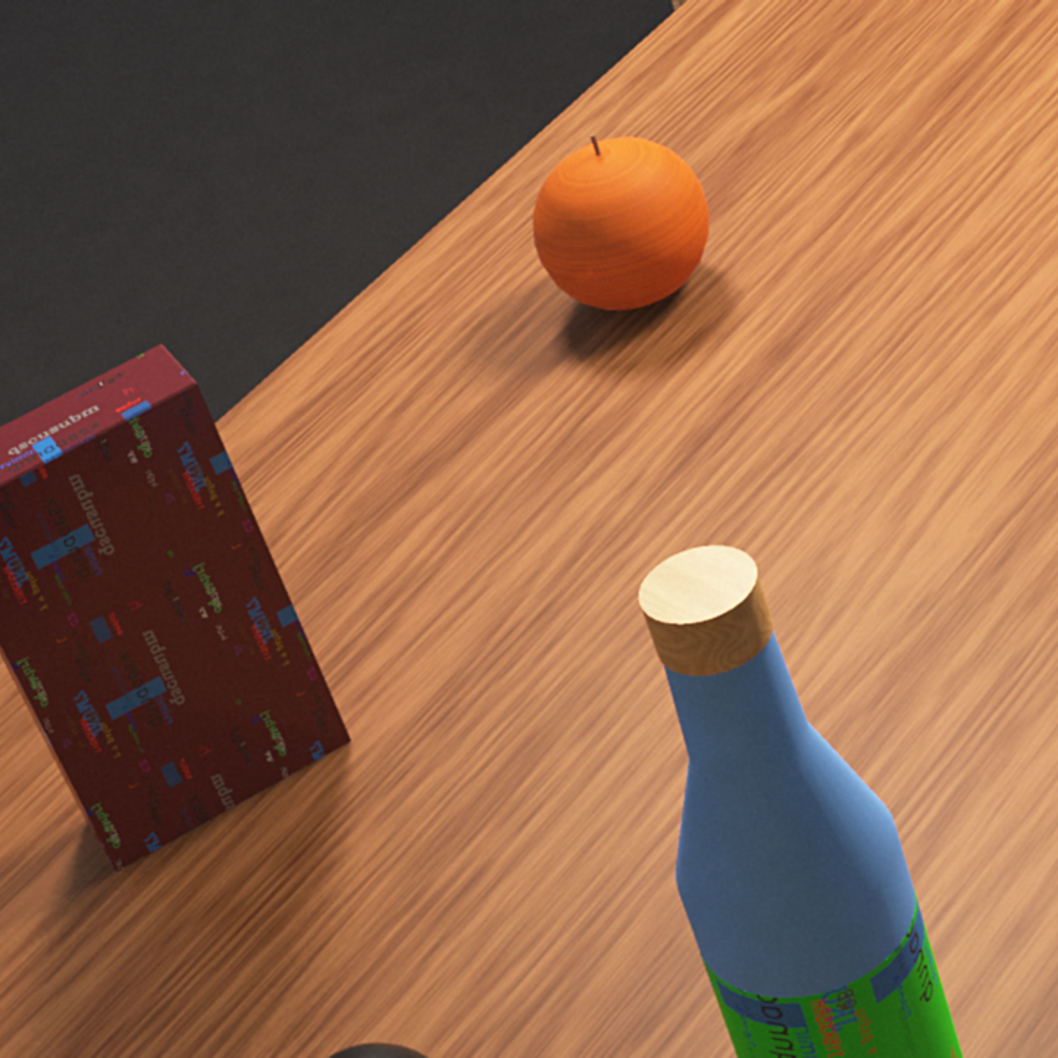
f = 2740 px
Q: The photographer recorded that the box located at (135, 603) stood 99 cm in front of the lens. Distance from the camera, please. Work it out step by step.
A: Depth ~ 99.0 cm (from the question)
So the depth is 99.0 cm.
